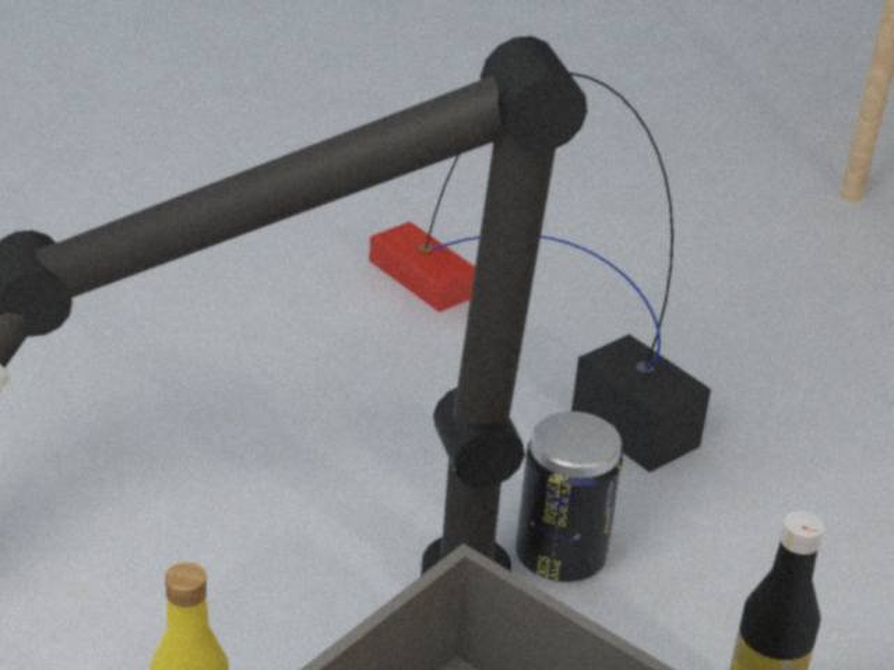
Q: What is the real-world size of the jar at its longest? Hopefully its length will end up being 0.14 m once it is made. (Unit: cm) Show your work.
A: Depth ≈ 158.9 cm
Edges: (555, 579), (580, 414)
Apparent span = √((580 − 555)² + (579 − 414)²) = 167 px
Focal length ≈ 1770 px
Actual span = depth × apparent span ÷ focal length = 158.9 × 167 ÷ 1770 = 15.0 cm
